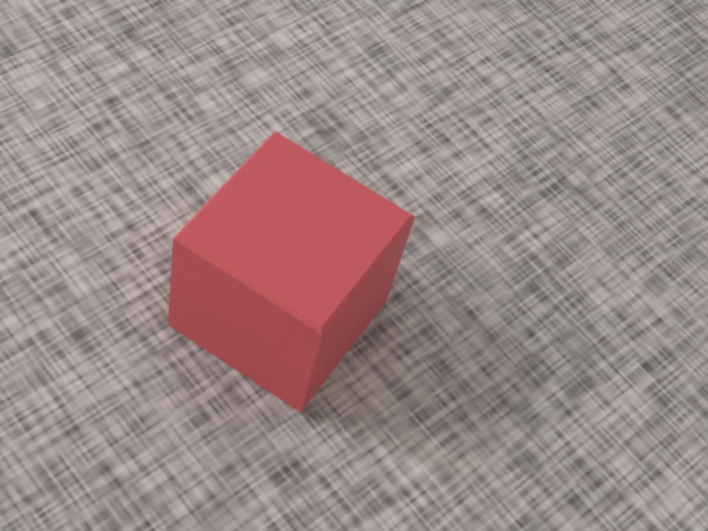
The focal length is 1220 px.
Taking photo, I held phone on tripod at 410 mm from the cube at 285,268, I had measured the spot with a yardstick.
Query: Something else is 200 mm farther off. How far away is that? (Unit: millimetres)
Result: It works out to 610 mm.
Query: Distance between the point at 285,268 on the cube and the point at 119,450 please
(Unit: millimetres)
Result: 90 mm
